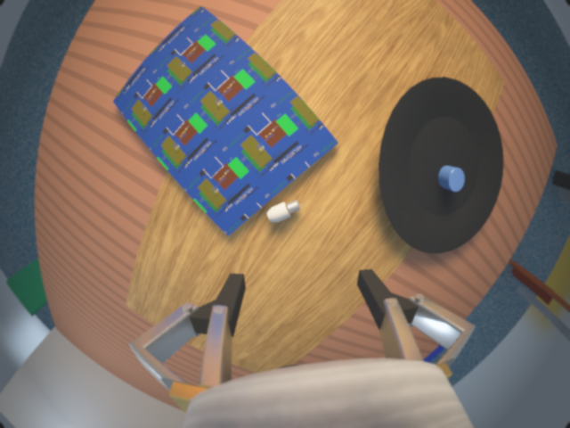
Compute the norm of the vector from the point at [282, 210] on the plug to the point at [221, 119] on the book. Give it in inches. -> 4.5 in.
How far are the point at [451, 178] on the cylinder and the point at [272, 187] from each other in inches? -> 8.4 in.
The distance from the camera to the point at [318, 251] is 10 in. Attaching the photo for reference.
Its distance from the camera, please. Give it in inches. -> 10 in.
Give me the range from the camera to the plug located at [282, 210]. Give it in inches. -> 8.7 in.
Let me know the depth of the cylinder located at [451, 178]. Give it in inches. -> 7.8 in.
